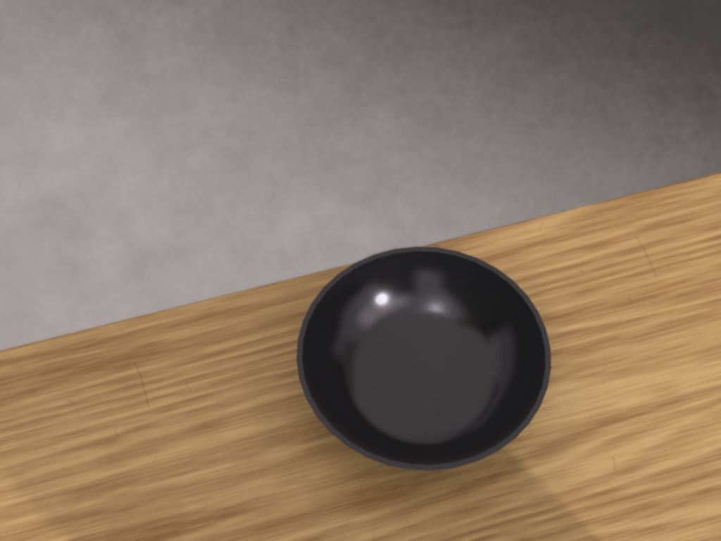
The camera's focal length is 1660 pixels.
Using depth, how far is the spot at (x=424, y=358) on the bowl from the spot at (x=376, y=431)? 5.3 centimetres.
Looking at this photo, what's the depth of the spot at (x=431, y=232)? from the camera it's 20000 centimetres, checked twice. 20000 centimetres can't be right. It looks like about 208.5 centimetres.
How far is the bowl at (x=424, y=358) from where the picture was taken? 91.9 centimetres.
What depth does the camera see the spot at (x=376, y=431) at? 89.3 centimetres.
